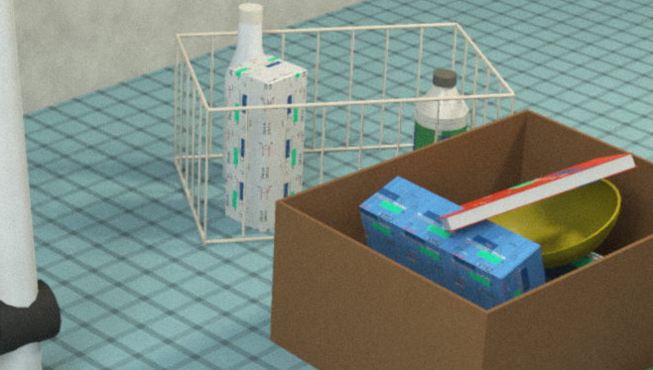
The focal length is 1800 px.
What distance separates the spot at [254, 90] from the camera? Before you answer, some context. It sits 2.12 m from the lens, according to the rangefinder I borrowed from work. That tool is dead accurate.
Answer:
2.12 m
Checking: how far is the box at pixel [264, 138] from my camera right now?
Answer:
2.13 m
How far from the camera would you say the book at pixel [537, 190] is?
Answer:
1.86 m
